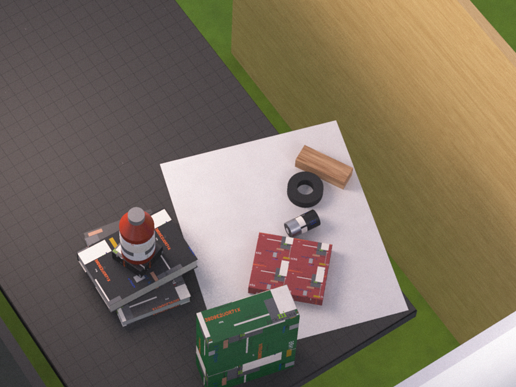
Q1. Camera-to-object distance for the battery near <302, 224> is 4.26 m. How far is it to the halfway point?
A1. 2.13 m.

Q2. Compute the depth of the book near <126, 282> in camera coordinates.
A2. Approx. 4.15 m.

